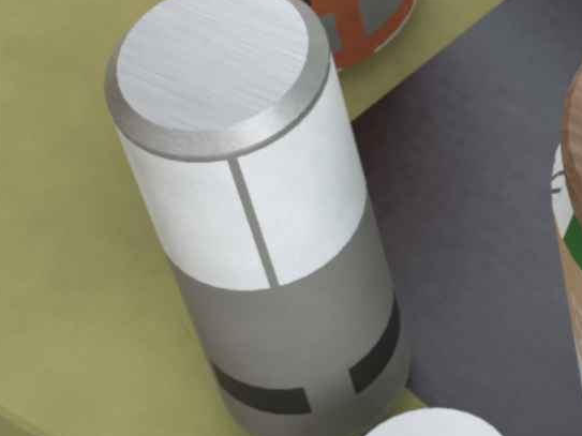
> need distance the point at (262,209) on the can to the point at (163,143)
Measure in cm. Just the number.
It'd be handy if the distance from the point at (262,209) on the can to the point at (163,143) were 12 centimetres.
3
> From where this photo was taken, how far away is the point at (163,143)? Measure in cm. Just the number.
52.1
